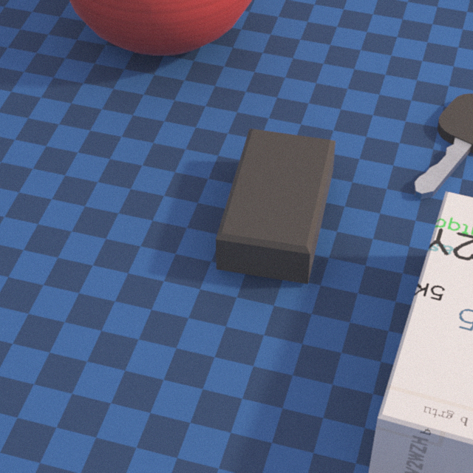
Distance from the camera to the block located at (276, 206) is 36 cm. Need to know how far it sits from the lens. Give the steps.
Depth = 36.0 cm (from the question)
No estimate is needed, so the answer is 36.0 cm.
